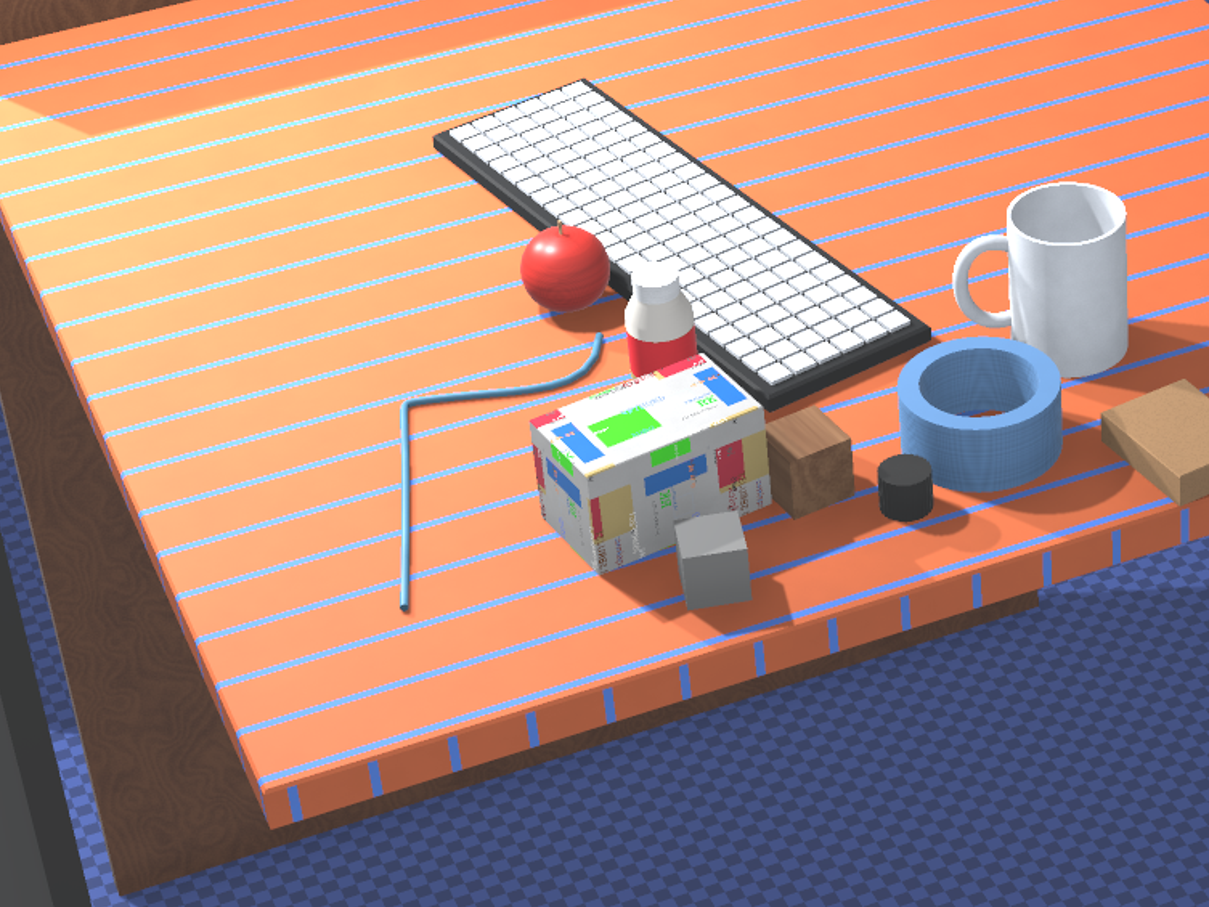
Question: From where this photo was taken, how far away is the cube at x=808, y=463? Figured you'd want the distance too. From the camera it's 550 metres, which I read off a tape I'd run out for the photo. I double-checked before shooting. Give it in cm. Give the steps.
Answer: 550 metres can't be right, so I'll go by the picture.
Actual size ≈ 5.3 cm
Endpoints: (770, 476), (850, 443)
Size in the image = √((850 − 770)² + (476 − 443)²) = 87 px
Focal length ≈ 3550 px
Depth = focal length × actual size / size in the image = 3550 × 5.3 / 87 = 216.3 cm
